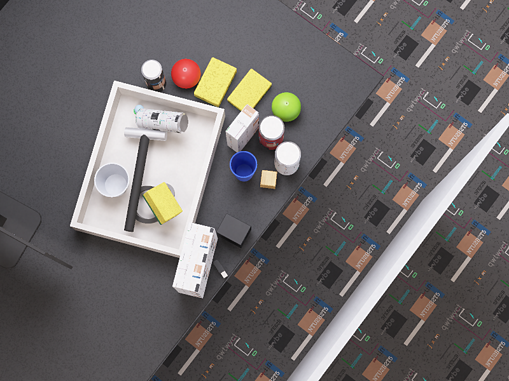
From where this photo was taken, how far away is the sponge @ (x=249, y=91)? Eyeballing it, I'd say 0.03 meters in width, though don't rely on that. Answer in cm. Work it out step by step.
Real span: about 7.2 cm
Opposite edges: (238, 84), (259, 100)
Apparent span = sqrt((259 - 238)^2 + (100 - 84)^2) = 26 px
Focal length: about 1000 px
Depth = focal length * real span / apparent span = 1000 * 7.2 / 26 = 276.9 cm
